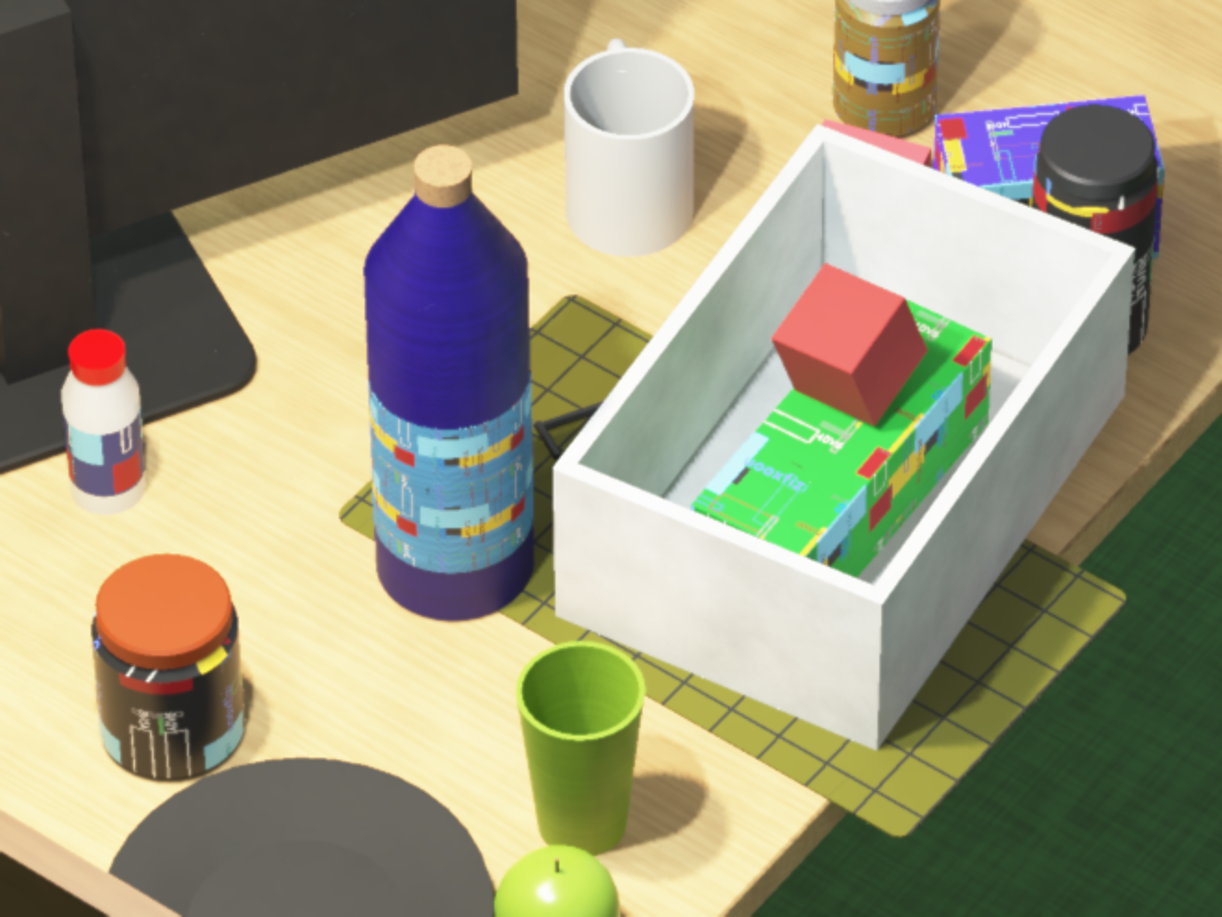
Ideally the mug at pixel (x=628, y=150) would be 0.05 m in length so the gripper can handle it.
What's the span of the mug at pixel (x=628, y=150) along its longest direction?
0.12 m
